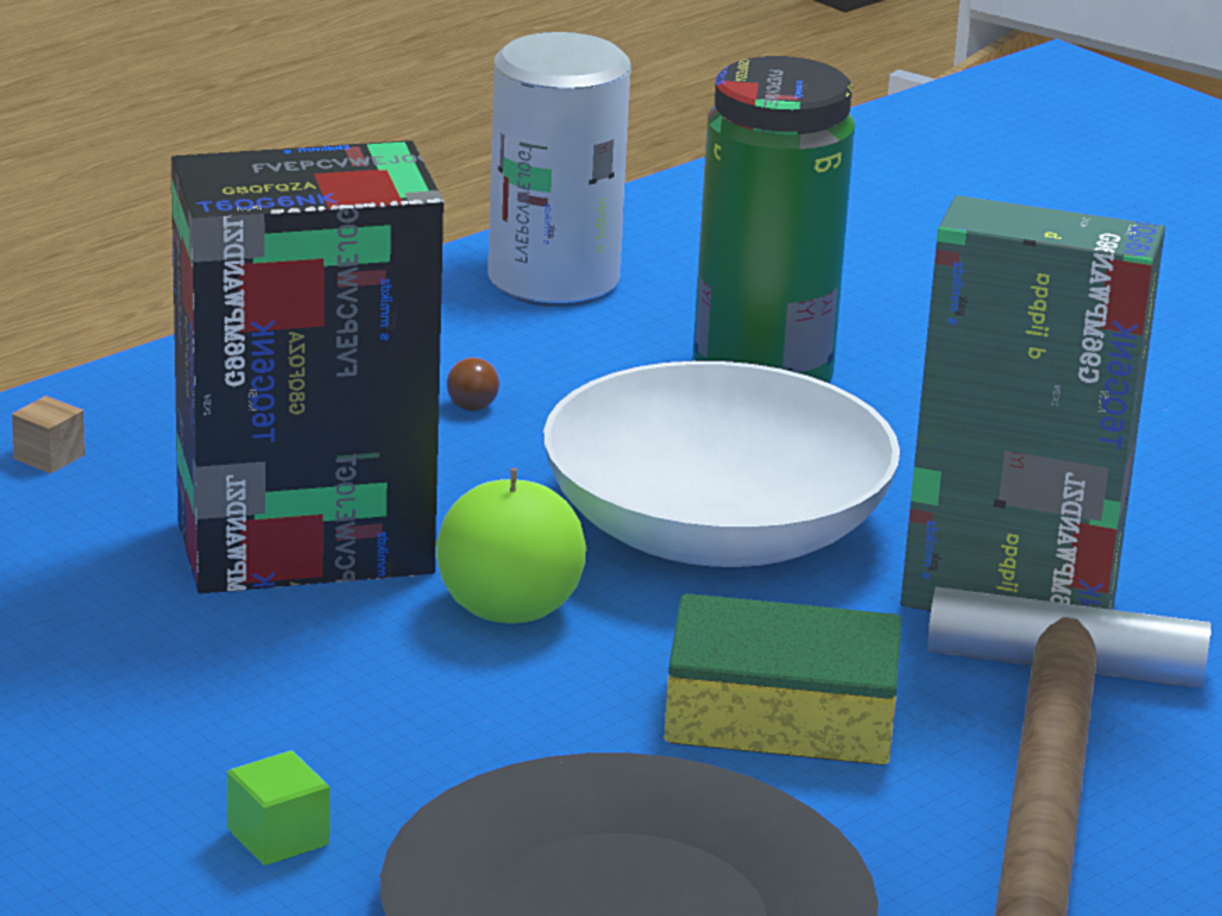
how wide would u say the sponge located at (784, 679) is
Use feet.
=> 0.3 ft
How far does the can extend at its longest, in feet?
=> 0.4 ft
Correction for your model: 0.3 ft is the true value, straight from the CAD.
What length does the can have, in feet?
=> 0.3 ft
